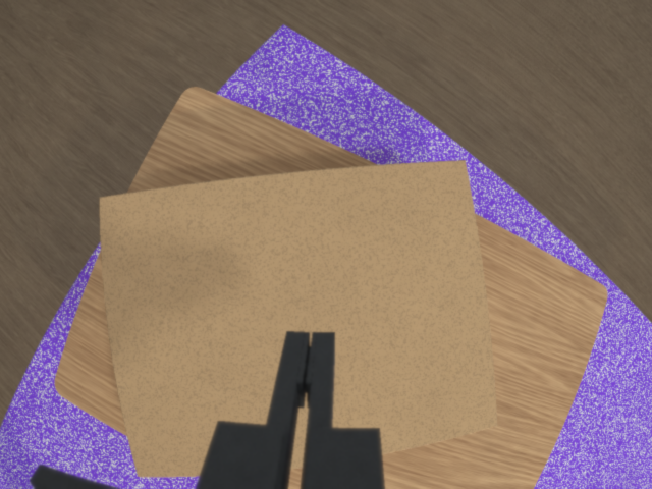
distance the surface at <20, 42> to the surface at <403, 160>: 70 inches
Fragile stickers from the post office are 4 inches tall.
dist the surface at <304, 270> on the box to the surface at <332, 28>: 53 inches
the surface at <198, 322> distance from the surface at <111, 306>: 2 inches
